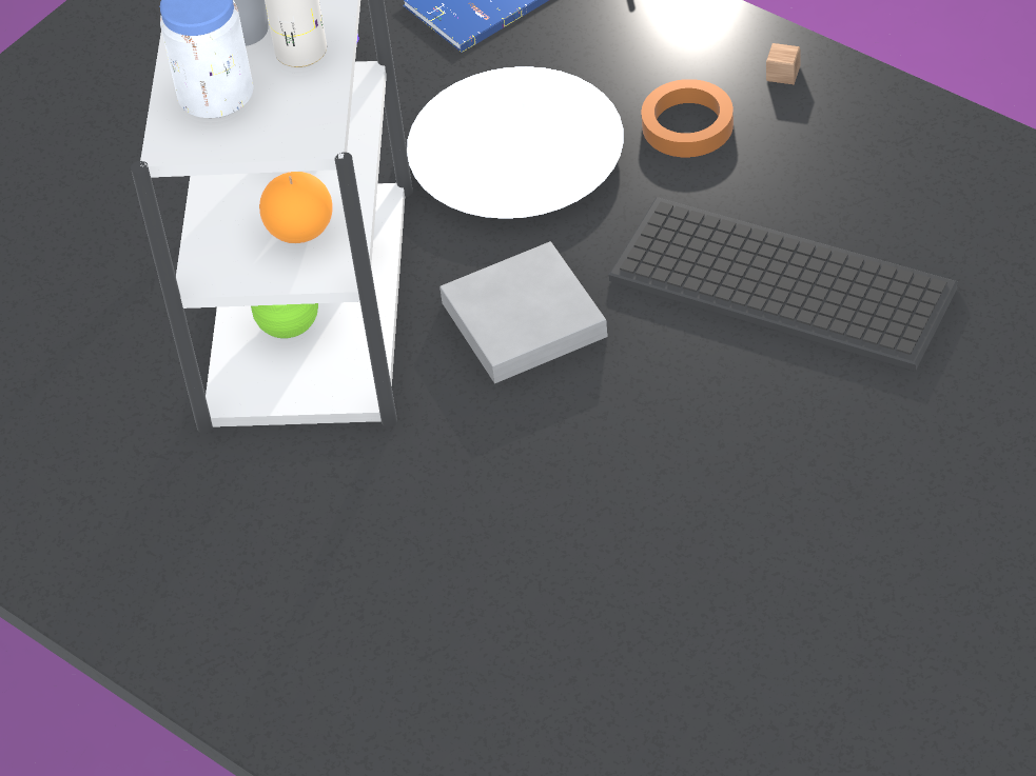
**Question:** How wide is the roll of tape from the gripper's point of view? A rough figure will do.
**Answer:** 0.1 m

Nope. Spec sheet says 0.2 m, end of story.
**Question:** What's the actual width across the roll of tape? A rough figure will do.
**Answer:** 0.2 m

